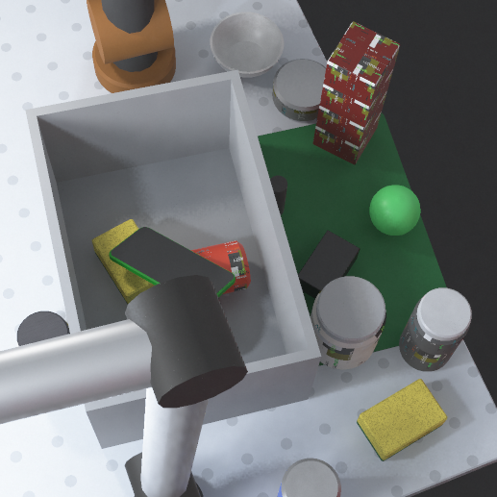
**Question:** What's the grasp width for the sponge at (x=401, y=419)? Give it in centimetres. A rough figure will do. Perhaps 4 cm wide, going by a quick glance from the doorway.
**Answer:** 6

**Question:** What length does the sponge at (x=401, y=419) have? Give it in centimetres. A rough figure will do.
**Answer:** 10

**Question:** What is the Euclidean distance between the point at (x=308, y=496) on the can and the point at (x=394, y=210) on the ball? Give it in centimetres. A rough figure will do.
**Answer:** 40

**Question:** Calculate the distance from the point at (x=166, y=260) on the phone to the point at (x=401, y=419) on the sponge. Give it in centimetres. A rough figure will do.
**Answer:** 34

